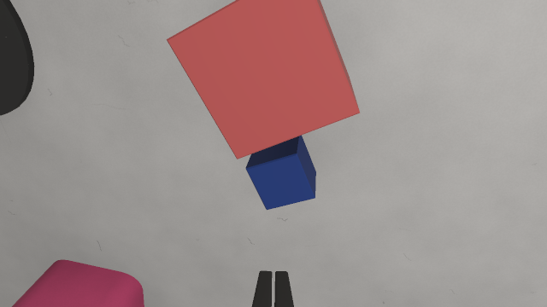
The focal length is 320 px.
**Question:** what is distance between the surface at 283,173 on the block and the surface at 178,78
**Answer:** They're about 7.4 cm apart.

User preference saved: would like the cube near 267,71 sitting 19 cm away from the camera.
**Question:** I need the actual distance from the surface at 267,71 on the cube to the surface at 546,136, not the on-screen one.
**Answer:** That's roughly 14.4 cm.

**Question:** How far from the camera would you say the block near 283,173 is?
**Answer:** 15.2 cm from the camera.

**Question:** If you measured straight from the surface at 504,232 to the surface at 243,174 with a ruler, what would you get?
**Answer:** Close to 15.5 cm.

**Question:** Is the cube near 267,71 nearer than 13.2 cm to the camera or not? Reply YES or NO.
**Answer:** YES.

